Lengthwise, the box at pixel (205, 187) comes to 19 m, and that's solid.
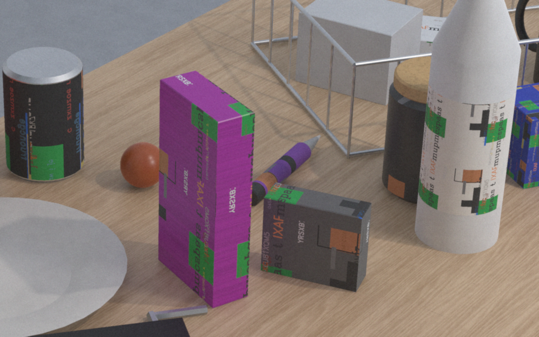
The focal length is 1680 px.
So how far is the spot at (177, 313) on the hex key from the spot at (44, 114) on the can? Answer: 26 cm
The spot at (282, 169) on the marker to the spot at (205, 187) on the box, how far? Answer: 23 cm
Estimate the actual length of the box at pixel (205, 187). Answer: That 19 m doesn't fit this picture. I'd estimate 19 cm.
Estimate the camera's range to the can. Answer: 154 cm
